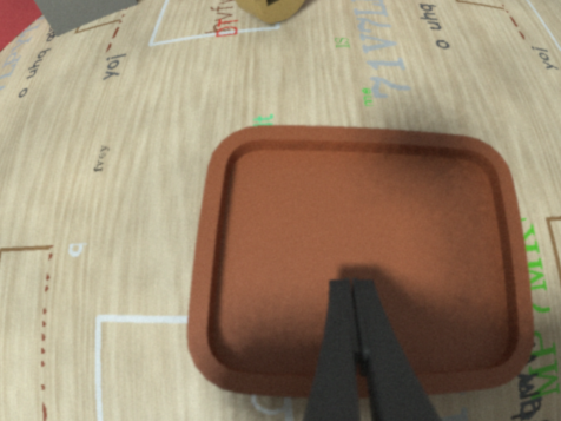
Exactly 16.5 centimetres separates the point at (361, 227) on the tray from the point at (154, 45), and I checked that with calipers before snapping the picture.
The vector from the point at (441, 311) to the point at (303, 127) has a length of 9.2 centimetres.
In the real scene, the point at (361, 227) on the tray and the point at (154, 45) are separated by 16.5 centimetres, point to point.
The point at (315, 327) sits 12.2 centimetres from the camera.
